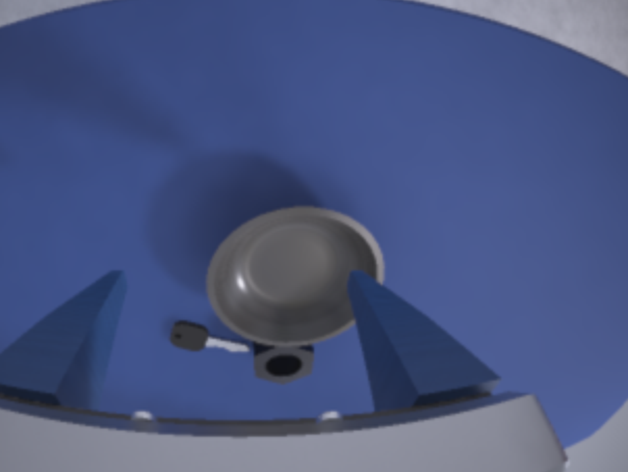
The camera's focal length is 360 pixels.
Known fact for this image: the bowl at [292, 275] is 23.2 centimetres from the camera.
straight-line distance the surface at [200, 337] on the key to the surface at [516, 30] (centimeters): 30.2
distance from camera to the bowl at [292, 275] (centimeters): 23.2
